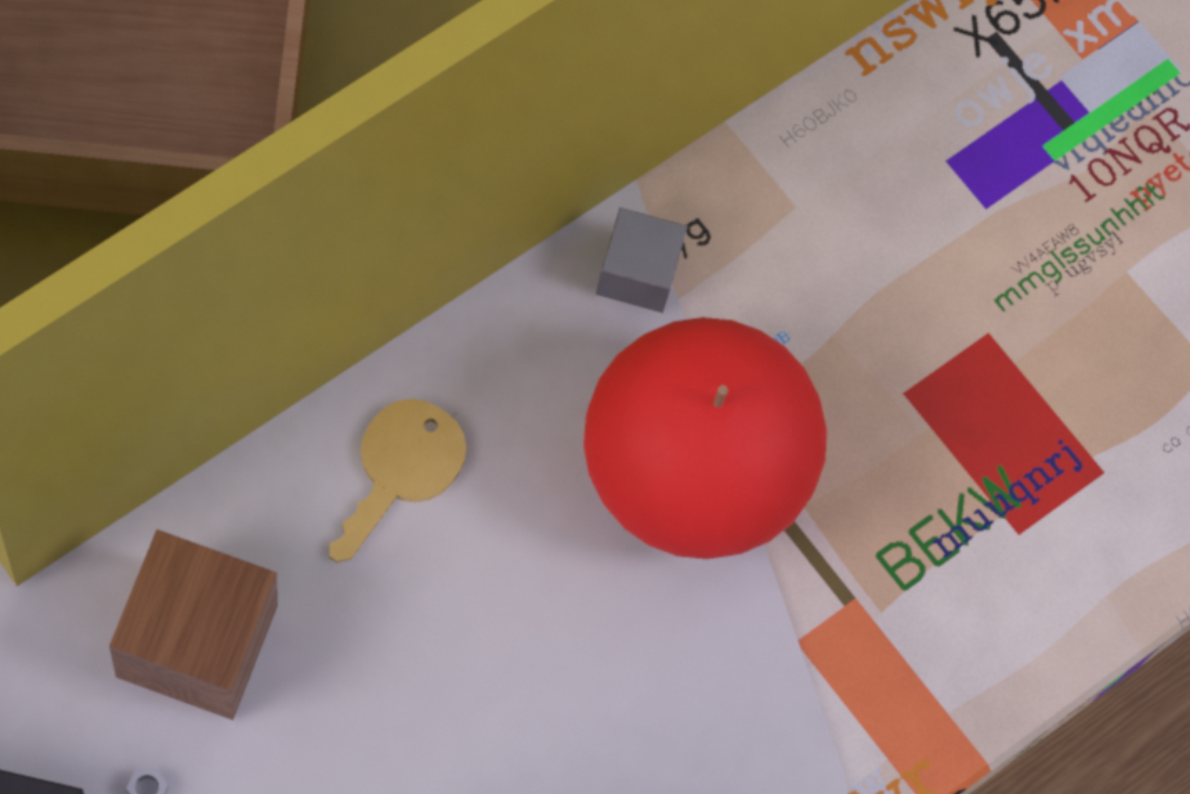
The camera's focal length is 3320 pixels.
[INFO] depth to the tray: 92 centimetres.
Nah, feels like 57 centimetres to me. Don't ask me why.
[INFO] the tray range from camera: 92 centimetres.
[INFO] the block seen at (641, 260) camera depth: 92 centimetres.
